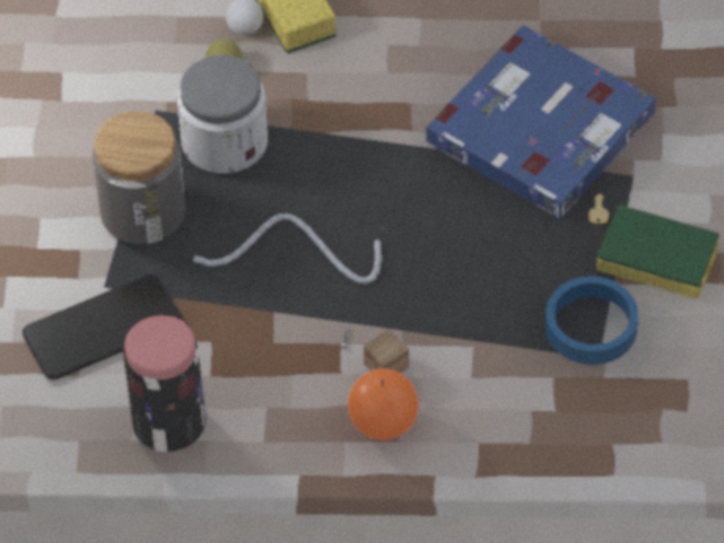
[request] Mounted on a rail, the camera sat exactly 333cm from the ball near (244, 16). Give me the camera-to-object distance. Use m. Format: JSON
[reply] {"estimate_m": 3.33}
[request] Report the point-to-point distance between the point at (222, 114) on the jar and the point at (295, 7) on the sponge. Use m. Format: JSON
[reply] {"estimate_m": 0.19}
